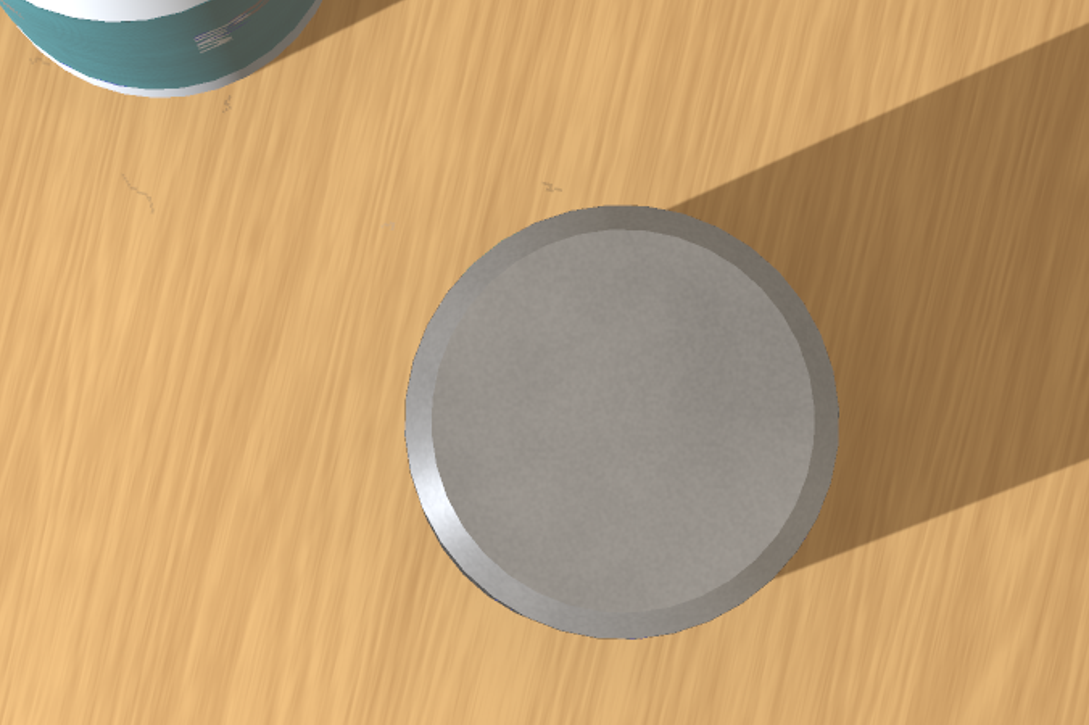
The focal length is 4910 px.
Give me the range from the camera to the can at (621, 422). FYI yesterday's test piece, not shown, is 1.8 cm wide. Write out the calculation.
Real size ≈ 6.6 cm
Opposite edges: (416, 490), (827, 353)
Size in the image = √((827 − 416)² + (490 − 353)²) = 433 px
Distance = focal length × real size ÷ size in the image = 4910 × 6.6 ÷ 433 = 74.8 cm
